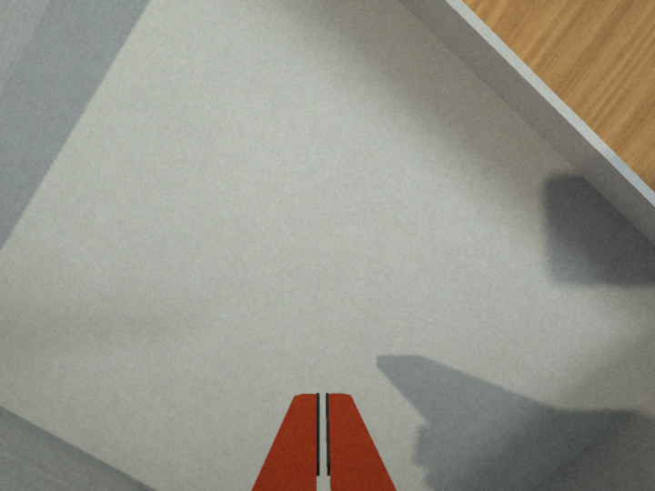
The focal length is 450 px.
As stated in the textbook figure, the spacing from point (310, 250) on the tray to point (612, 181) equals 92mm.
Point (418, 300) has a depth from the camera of 161mm.
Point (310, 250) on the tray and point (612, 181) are 92mm apart.
